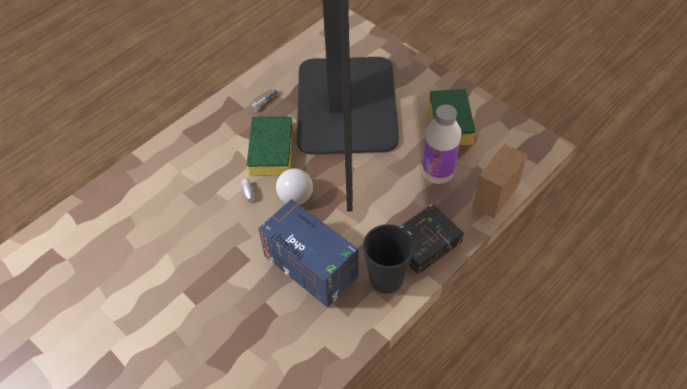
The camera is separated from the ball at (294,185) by 104.4 centimeters.
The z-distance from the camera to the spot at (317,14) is 226.4 centimeters.
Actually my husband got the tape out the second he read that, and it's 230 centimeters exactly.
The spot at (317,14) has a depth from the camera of 230 centimeters.
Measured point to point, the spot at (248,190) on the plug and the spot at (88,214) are 25.7 centimeters apart.
